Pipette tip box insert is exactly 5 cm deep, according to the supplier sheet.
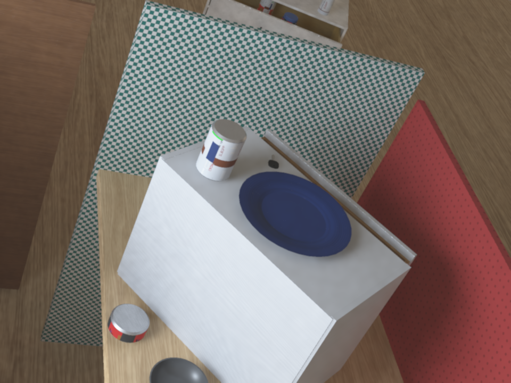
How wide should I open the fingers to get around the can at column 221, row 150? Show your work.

Distance from the camera ≈ 160.8 cm
Endpoints: (204, 142), (237, 157)
Apparent size = √((237 − 204)² + (157 − 142)²) = 36 px
Focal length ≈ 800 px
Real size = distance from the camera × apparent size ÷ focal length = 160.8 × 36 ÷ 800 = 7.2 cm
